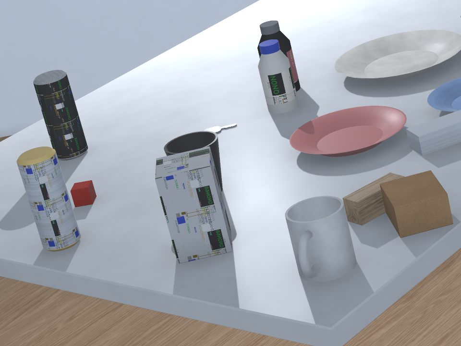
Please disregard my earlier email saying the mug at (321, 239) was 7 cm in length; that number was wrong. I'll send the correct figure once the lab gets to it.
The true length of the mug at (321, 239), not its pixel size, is 10 cm.
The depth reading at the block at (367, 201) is 181 cm.
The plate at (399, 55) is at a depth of 236 cm.
